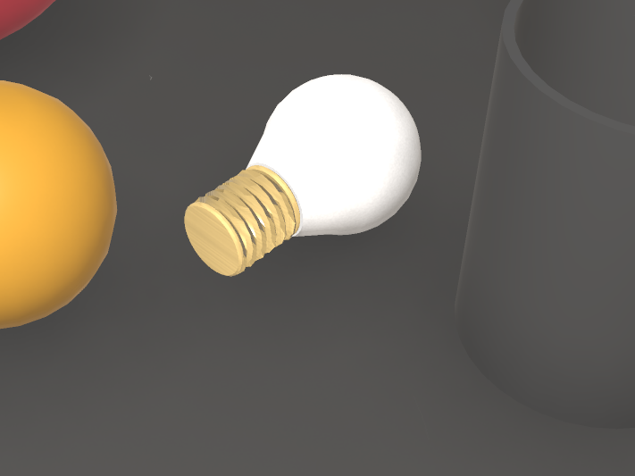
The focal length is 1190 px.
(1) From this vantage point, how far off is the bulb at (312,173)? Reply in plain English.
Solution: 356 mm.
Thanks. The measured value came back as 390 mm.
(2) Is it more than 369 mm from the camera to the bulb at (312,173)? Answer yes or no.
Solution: Yes.
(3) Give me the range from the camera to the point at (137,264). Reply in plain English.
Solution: Depth: 416 mm.
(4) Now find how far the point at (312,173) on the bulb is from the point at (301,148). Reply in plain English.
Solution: 9 mm
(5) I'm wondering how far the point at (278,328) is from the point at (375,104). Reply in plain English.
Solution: Straight line: 82 mm.
